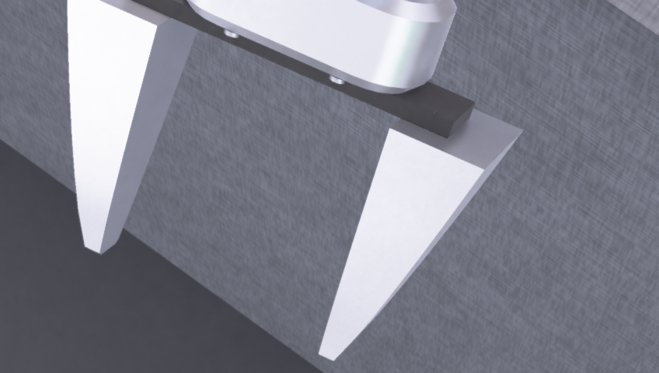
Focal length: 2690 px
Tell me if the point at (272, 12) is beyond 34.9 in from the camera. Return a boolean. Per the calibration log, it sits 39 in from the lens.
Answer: True
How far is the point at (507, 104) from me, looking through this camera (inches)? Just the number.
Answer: 49.9
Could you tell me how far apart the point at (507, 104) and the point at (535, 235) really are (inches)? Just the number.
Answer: 6.6
